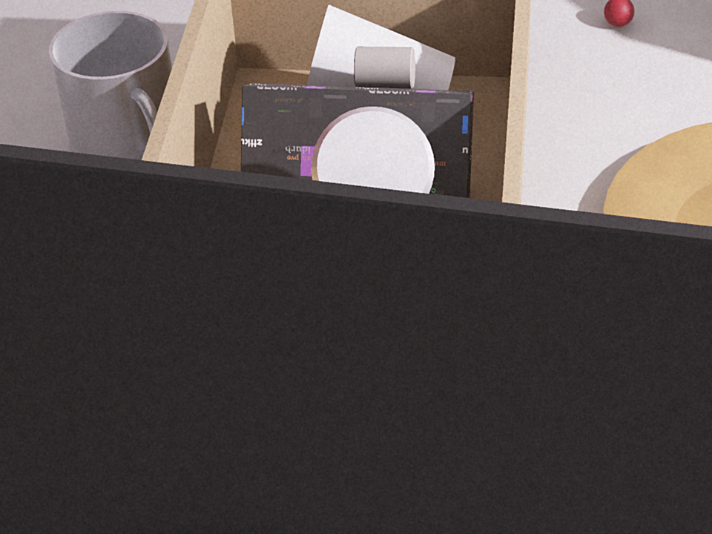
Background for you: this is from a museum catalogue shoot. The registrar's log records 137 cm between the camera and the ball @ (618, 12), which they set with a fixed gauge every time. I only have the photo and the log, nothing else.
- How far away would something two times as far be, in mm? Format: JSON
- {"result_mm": 2740}
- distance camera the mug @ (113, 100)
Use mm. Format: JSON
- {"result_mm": 1206}
